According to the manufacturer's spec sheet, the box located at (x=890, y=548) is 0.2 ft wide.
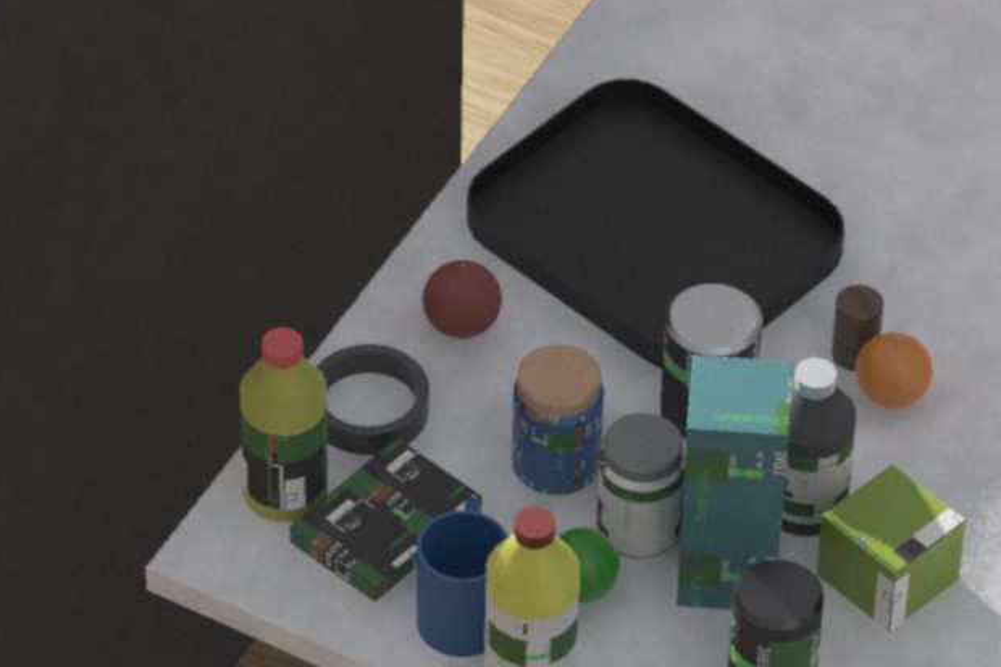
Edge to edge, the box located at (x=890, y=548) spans 0.2 ft.
